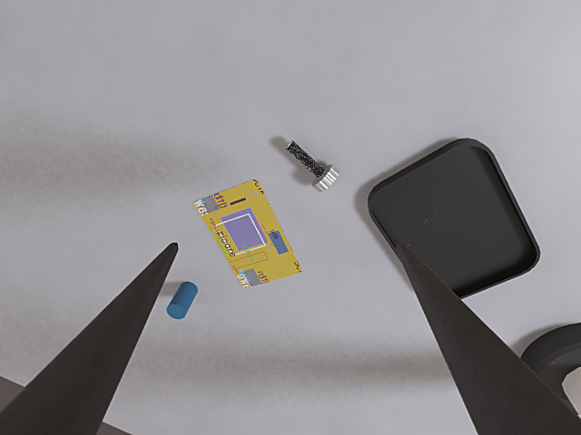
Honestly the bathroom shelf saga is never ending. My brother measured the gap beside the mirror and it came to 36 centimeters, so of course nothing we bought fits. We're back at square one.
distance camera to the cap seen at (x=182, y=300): 28 centimeters
